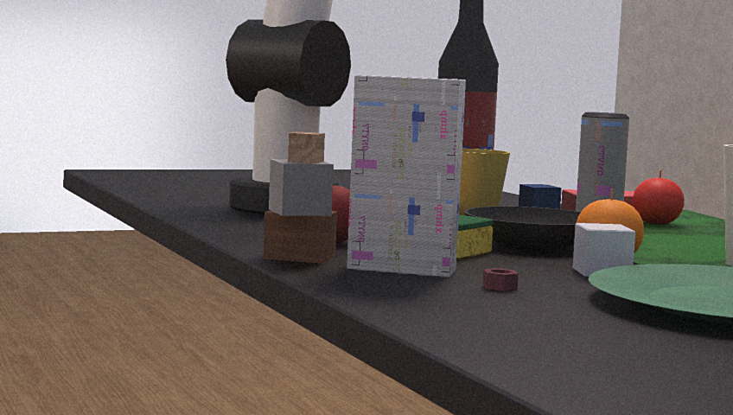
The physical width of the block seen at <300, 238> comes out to 4 cm.
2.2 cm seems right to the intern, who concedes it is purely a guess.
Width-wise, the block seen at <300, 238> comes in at 4 cm.
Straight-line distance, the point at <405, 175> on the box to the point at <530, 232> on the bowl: 19.8 cm.
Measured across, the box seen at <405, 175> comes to 9.3 cm.
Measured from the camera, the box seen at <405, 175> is 96.2 cm away.
